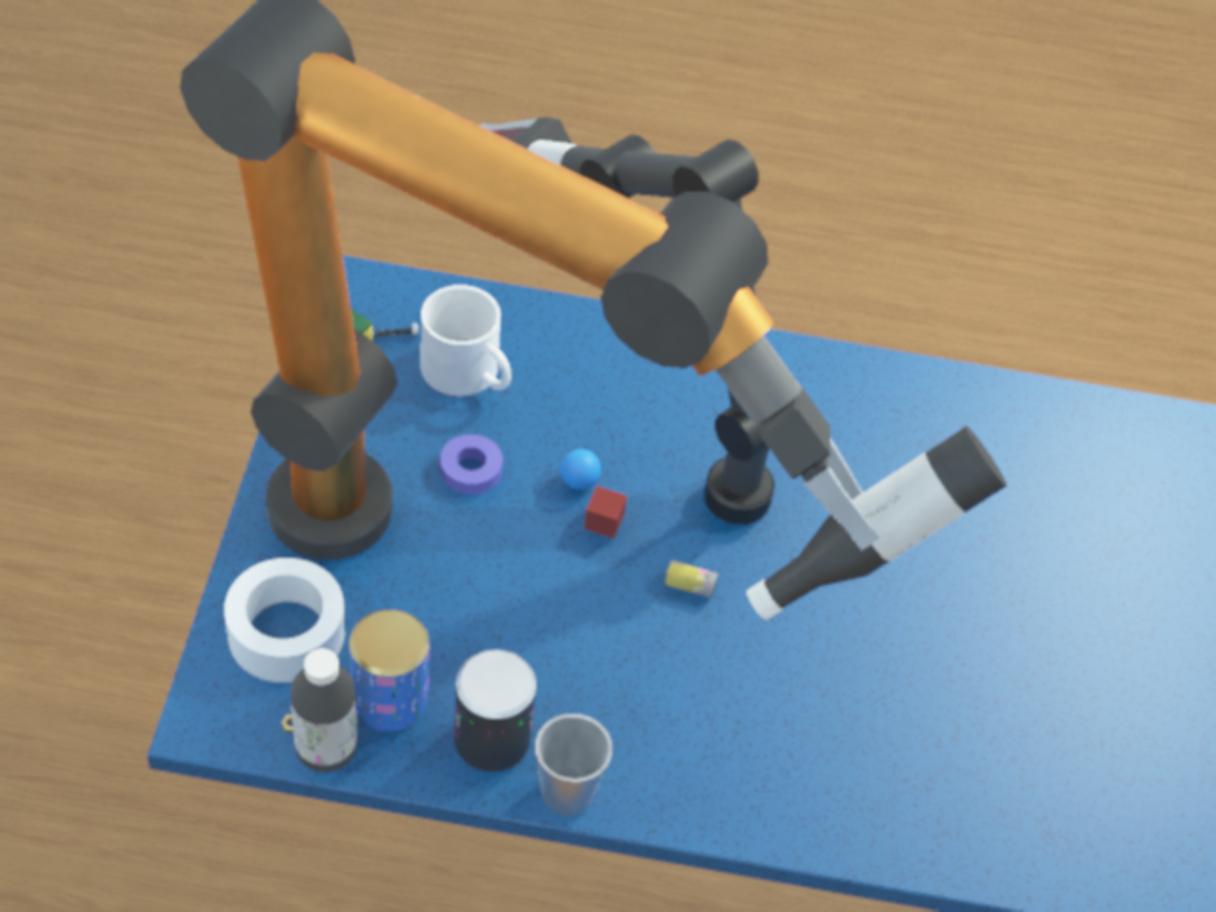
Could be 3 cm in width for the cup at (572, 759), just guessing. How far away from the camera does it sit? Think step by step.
Actual size ≈ 6.6 cm
Endpoints: (538, 764), (607, 764)
Size in the image = 607 - 538 = 69 px
Focal length ≈ 1970 px
Depth = focal length * actual size / size in the image = 1970 * 6.6 / 69 = 188.4 cm
